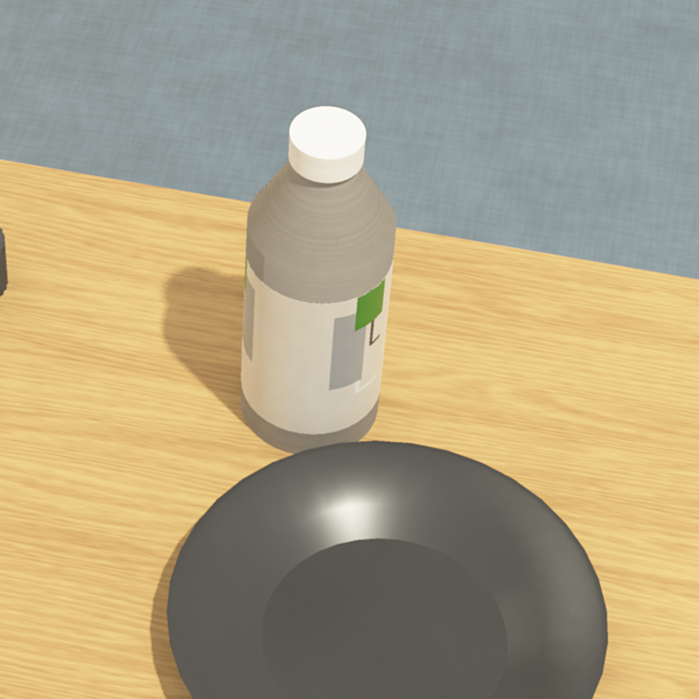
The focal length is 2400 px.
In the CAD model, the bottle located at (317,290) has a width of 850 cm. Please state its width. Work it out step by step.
850 cm can't be right, so I'll go by the picture.
Depth ≈ 98.9 cm
Edge pixels: (245, 277), (390, 283)
Size in the image = √((390 − 245)² + (283 − 277)²) = 145 px
Actual size = depth × size in the image / focal length = 98.9 × 145 / 2400 = 6.0 cm
